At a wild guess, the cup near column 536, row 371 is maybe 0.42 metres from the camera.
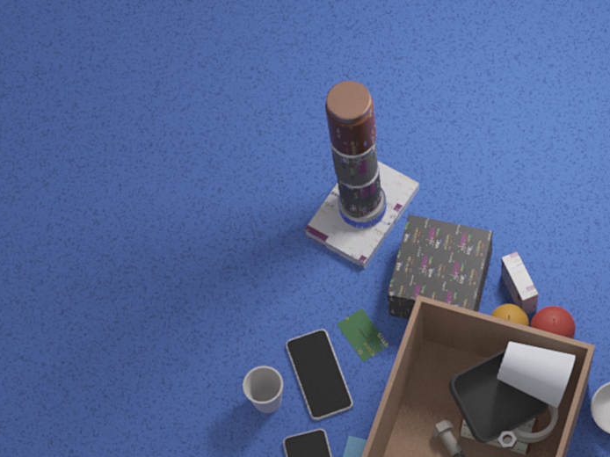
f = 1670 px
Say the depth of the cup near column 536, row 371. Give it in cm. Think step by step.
Physical span ≈ 10.6 cm
Opposite edges: (503, 361), (566, 382)
Span in the image = √((566 - 503)² + (382 - 361)²) = 66 px
Distance from the camera = focal length × physical span / span in the image = 1670 × 10.6 / 66 = 268.2 cm
